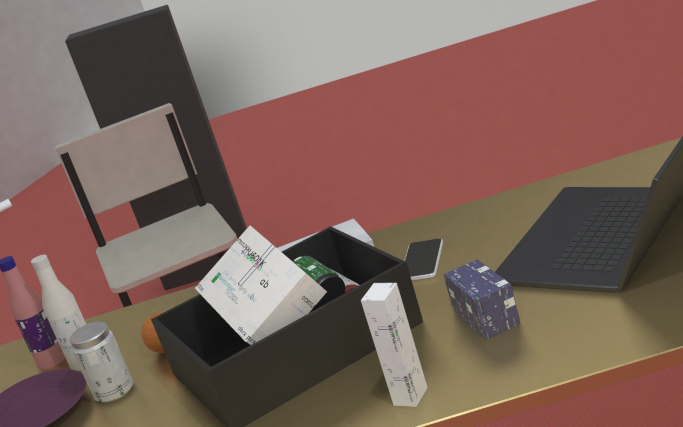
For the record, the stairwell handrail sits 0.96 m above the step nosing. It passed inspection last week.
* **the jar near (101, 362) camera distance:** 1.77 m.
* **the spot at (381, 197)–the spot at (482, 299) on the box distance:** 2.85 m.
